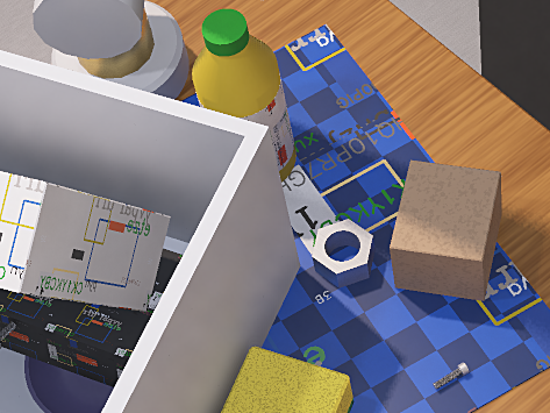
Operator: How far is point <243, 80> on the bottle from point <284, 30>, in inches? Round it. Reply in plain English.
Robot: Around 7 inches.
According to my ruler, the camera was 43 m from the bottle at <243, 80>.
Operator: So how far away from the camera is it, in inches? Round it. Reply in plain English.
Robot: About 43 inches, going by the photo. Is 43 m a typo?
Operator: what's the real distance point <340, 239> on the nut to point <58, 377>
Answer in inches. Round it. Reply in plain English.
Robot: About 9 inches apart.
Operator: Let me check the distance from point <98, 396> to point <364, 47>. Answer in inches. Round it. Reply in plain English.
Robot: Just about 13 inches.
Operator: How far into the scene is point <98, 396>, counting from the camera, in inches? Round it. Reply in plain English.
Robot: 44 inches or so.
